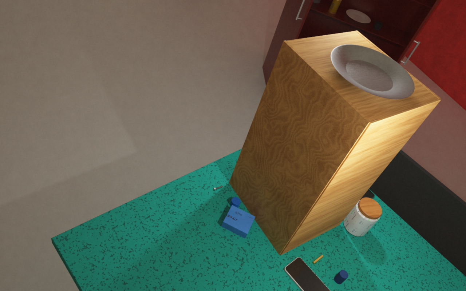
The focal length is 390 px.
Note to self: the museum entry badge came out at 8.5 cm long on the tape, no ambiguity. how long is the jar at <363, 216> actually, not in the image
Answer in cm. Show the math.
Depth ≈ 132.6 cm
Edges: (349, 231), (376, 201)
Size in pixels = √((376 − 349)² + (231 − 201)²) = 40 px
Physical size = depth × size in pixels ÷ focal length = 132.6 × 40 ÷ 390 = 13.6 cm
